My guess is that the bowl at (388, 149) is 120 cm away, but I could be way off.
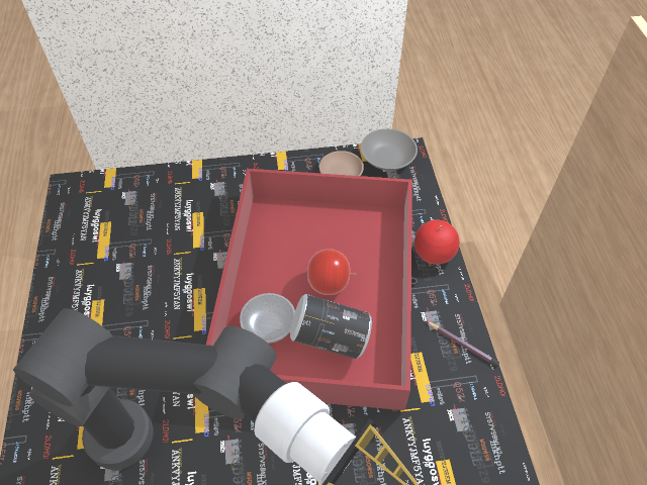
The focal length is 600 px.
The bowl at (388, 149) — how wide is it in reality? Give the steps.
Distance ≈ 120.5 cm
Edges: (361, 149), (417, 149)
Span in the image = 417 - 361 = 56 px
Physical span = distance · span in the image / focal length = 120.5 · 56 / 600 = 11.2 cm
